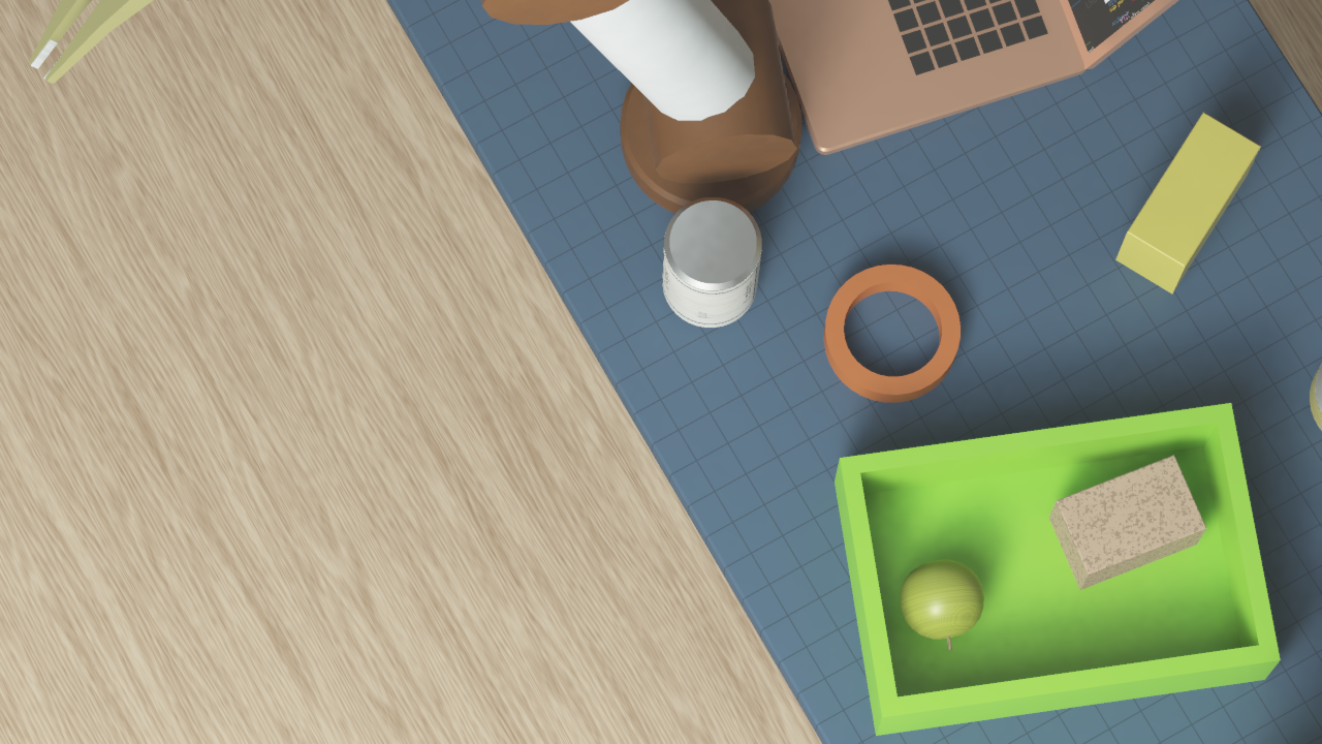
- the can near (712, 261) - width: 0.07 m
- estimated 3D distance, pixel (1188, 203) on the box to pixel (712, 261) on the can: 0.37 m
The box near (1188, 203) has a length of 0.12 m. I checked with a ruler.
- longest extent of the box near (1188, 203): 0.12 m
